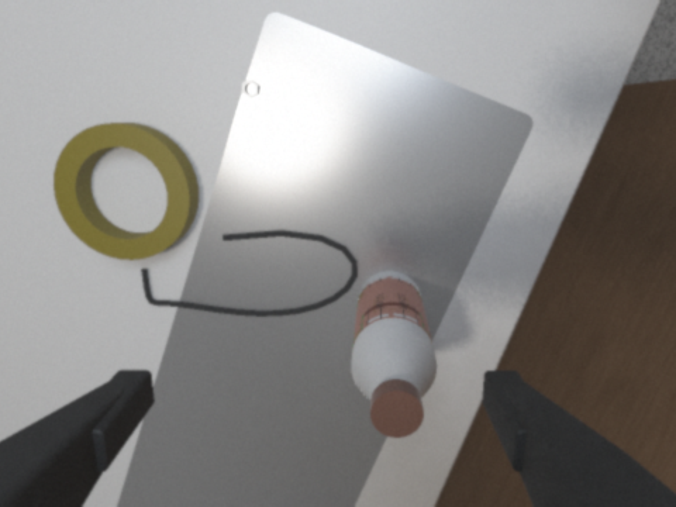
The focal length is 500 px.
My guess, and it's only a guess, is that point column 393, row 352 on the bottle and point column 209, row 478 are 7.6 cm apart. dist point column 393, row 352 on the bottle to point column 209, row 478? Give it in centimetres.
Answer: 31.3
